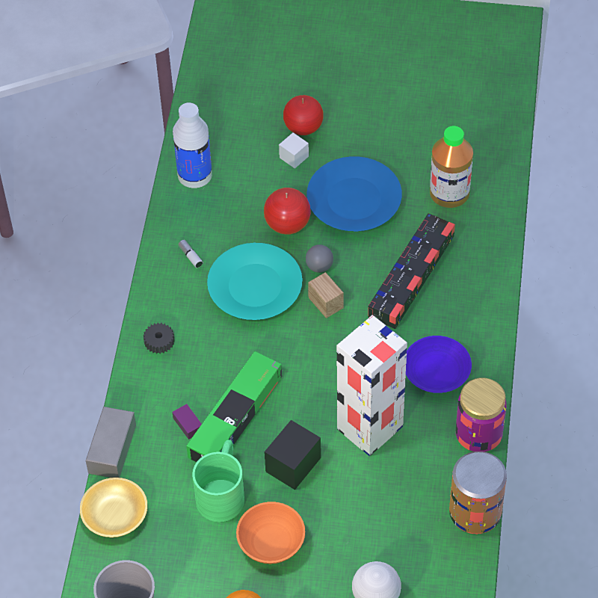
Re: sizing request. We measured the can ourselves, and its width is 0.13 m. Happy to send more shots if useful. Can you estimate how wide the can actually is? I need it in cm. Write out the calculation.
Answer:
Actual size = 13.0 cm (from the question)
Answer: 13.0 cm
